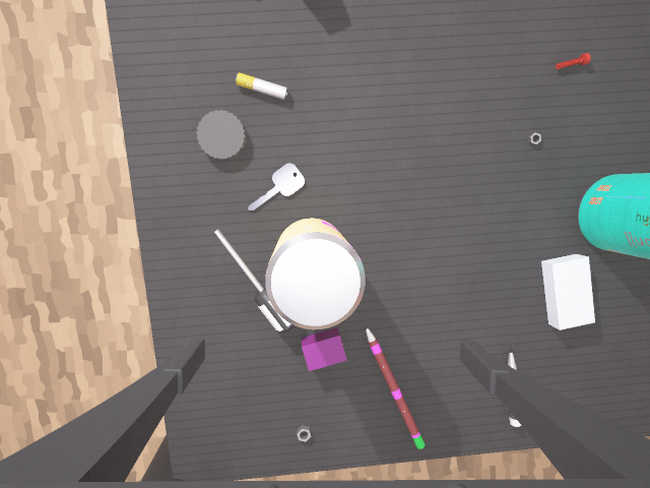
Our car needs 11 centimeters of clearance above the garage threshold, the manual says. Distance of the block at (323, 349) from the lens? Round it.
about 37 centimeters

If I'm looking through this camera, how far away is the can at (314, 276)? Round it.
about 26 centimeters

